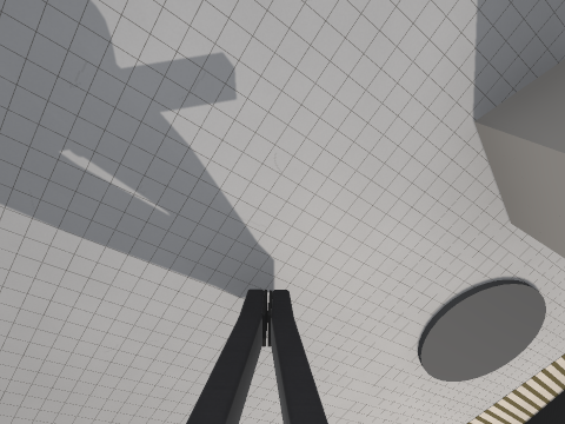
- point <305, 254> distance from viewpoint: 16.3 centimeters
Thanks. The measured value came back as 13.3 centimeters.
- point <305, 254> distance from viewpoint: 13.3 centimeters
